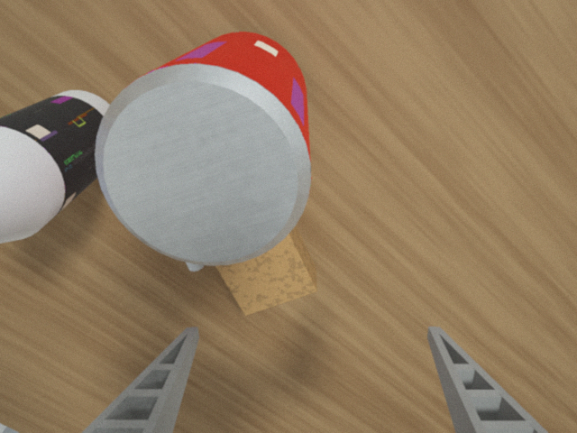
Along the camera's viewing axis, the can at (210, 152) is 12.8 centimetres out.
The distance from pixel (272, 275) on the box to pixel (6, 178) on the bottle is 14.4 centimetres.
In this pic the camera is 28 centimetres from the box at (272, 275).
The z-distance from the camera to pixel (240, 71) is 13.3 centimetres.
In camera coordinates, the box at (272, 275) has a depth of 28 centimetres.
